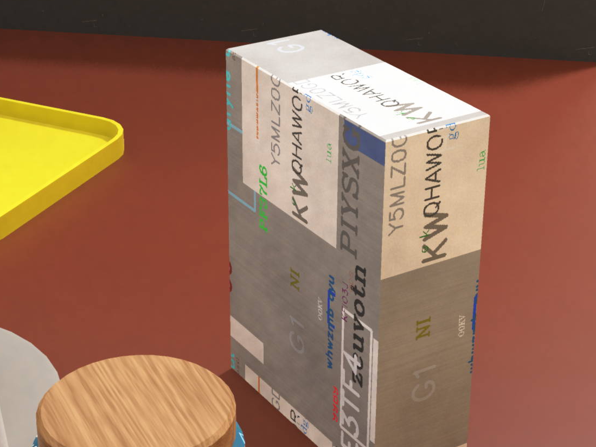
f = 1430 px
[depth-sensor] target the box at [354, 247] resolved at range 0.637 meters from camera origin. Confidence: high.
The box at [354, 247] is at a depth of 0.637 meters.
